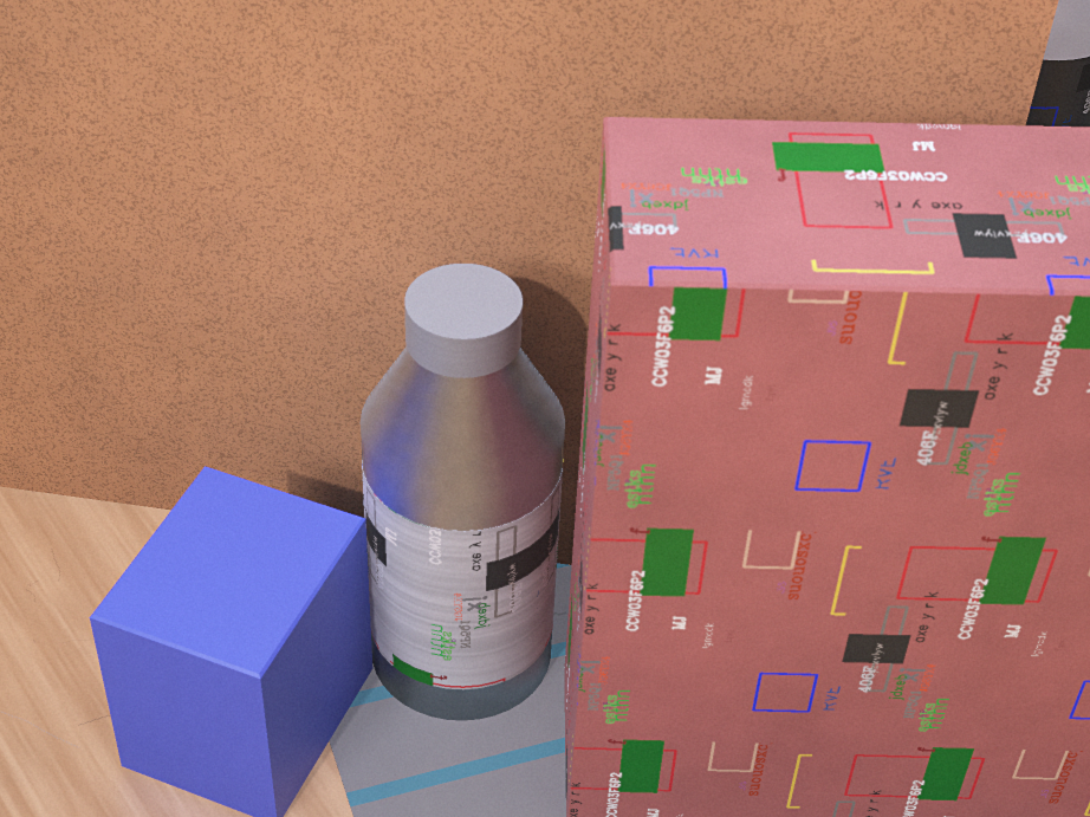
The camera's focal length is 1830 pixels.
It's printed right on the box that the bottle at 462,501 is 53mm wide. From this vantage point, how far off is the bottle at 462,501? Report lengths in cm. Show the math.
Actual size ~ 5.3 cm, as given
Endpoints: (363, 492), (560, 492)
Size in the image = 560 - 363 = 197 px
Depth = focal length * actual size / size in the image = 1830 * 5.3 / 197 = 49.2 cm
